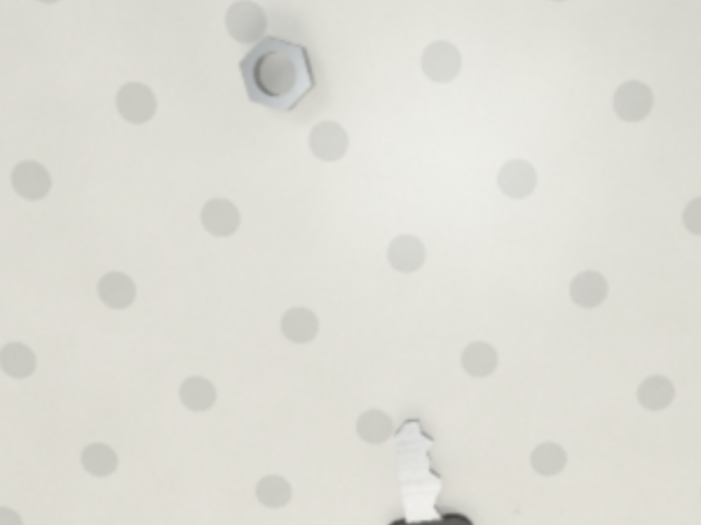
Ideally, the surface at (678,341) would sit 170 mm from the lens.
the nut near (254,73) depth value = 217 mm
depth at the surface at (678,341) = 223 mm
